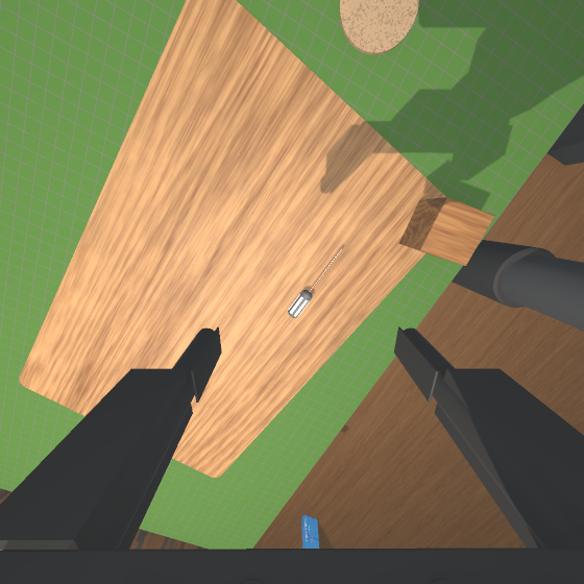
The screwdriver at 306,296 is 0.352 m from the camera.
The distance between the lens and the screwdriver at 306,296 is 0.352 m.
